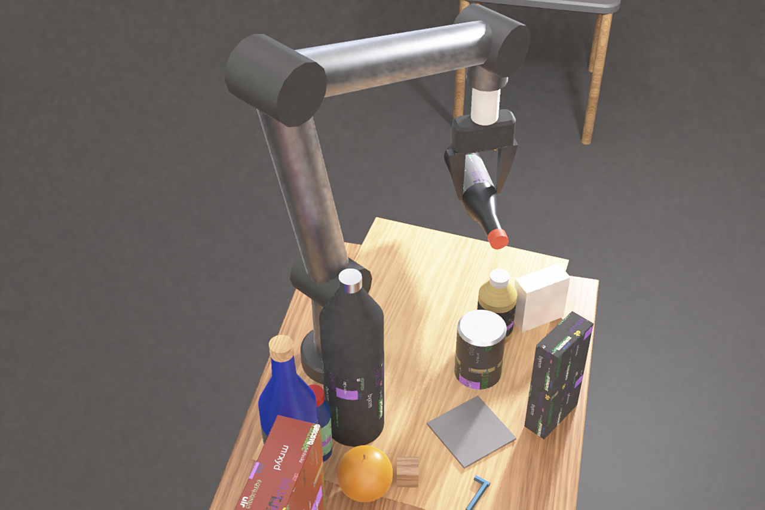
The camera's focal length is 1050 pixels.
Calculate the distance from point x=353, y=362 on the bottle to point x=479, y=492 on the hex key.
I get 0.27 m.
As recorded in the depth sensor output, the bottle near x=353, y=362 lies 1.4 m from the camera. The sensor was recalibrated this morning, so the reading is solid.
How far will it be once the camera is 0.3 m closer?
It works out to 1.1 m.
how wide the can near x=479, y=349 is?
0.07 m wide.
